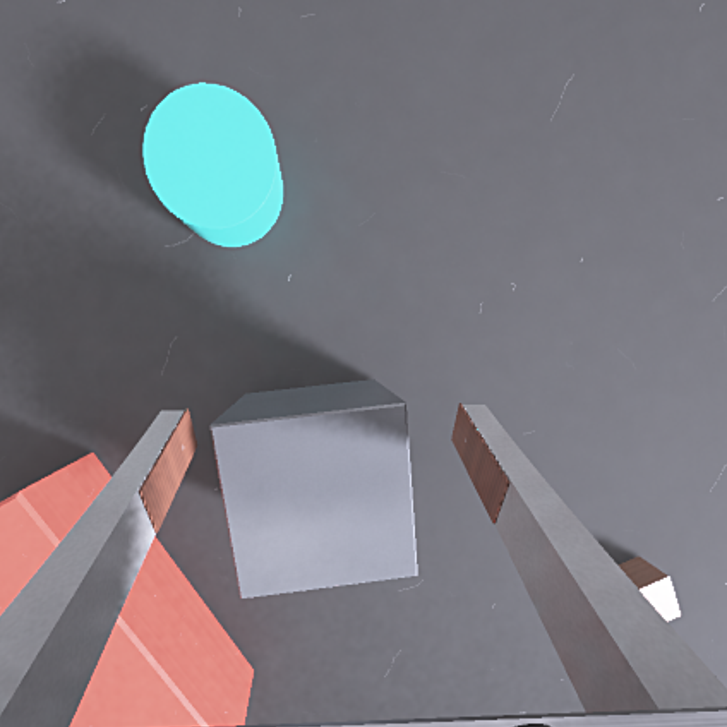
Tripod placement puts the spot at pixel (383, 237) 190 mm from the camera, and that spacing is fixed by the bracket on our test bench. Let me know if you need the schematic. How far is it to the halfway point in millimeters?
95 mm

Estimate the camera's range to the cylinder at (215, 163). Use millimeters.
roughly 147 mm

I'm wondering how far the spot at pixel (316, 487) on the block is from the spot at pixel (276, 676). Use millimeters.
roughly 173 mm

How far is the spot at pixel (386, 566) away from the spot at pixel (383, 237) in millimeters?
roughly 152 mm

